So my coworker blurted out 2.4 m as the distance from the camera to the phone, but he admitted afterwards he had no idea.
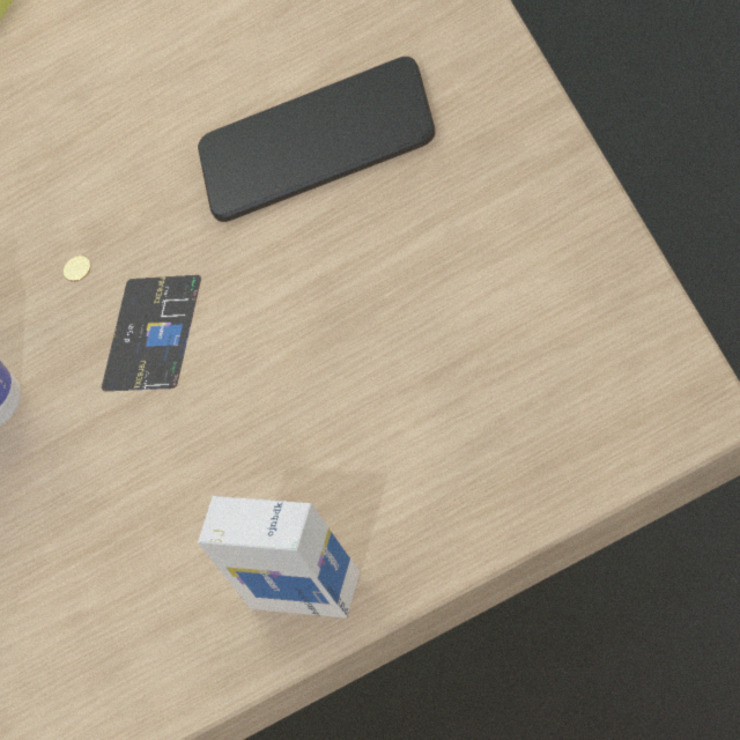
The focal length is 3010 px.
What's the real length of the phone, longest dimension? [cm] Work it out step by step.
Depth ≈ 196.7 cm
Edges: (205, 181), (426, 96)
Size in pixels = sqrt((426 - 205)^2 + (181 - 96)^2) = 237 px
True size = depth * size in pixels / focal length = 196.7 * 237 / 3010 = 15.5 cm
